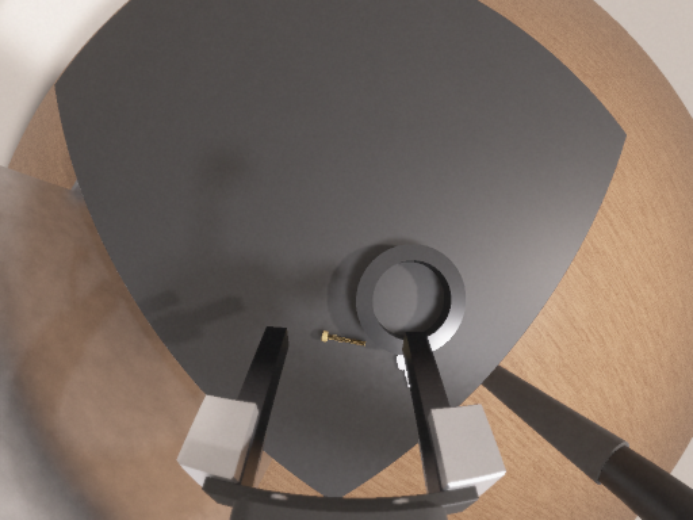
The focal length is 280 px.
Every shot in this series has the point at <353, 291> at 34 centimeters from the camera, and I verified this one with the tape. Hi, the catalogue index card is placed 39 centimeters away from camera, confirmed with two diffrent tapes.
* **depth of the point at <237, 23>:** 39 centimeters.
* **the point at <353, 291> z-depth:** 34 centimeters.
